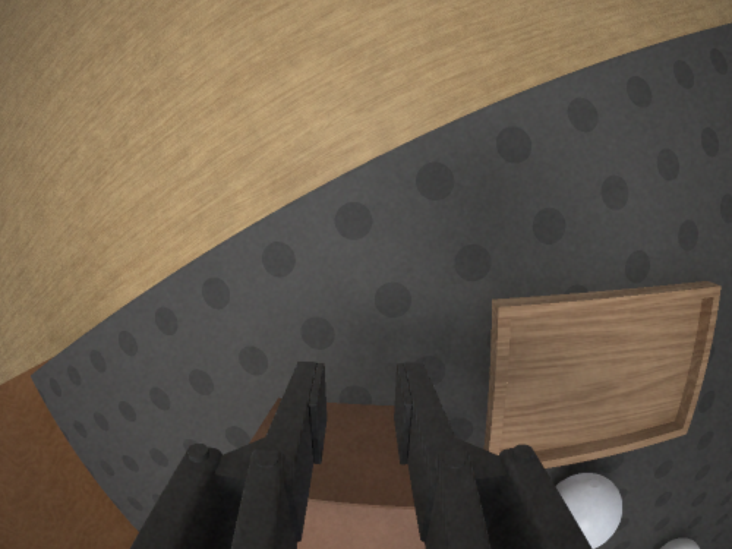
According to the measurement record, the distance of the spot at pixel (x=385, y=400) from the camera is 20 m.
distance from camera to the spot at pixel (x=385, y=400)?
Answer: Roughly 20 cm. The 20 m figure must have the wrong number or unit.
